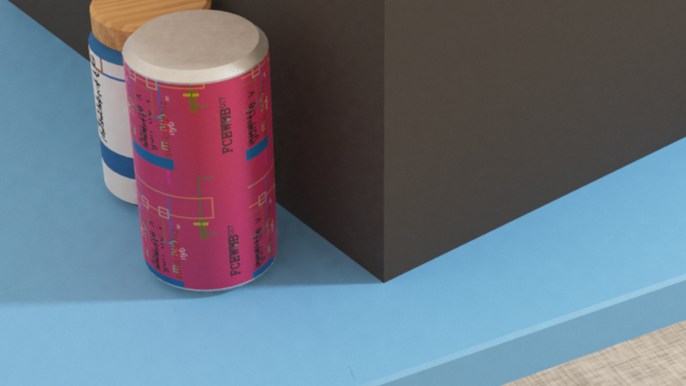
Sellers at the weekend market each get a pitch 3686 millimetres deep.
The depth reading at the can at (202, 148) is 690 millimetres.
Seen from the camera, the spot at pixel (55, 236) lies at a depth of 781 millimetres.
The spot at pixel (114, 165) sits 788 millimetres from the camera.
